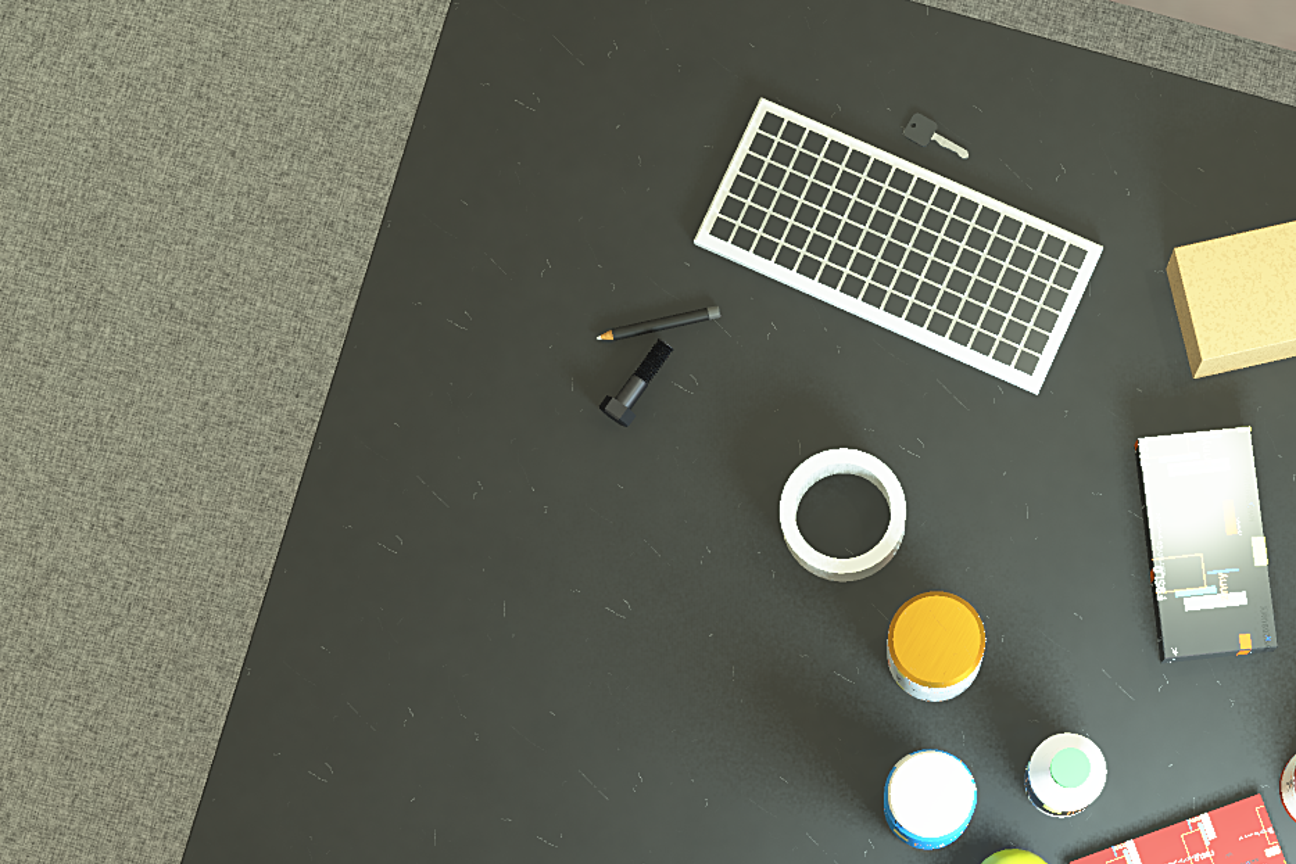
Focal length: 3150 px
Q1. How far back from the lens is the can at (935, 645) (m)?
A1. ~2.38 m

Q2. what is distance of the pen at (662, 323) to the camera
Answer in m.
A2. ~2.52 m

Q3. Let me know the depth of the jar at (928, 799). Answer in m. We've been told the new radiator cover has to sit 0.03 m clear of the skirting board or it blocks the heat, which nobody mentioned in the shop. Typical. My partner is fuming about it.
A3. ~2.34 m

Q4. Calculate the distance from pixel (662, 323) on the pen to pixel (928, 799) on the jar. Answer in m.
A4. ~0.46 m

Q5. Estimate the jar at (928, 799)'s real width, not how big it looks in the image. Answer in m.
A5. ~0.07 m

